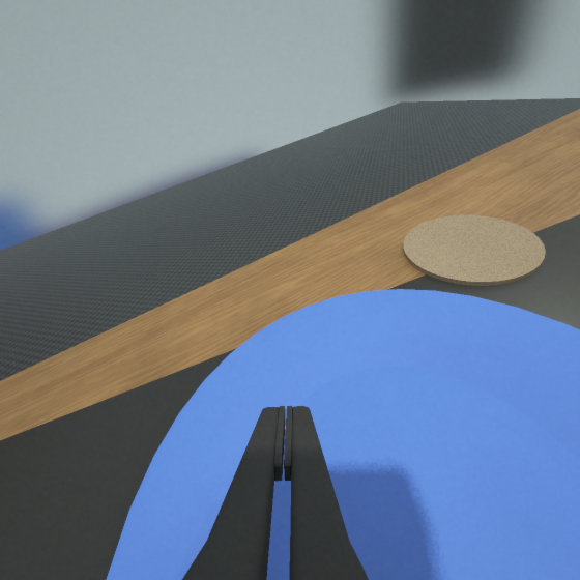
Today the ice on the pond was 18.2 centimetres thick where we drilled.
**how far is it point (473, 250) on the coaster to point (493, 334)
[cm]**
10 centimetres

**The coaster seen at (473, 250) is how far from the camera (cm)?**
22.6 centimetres

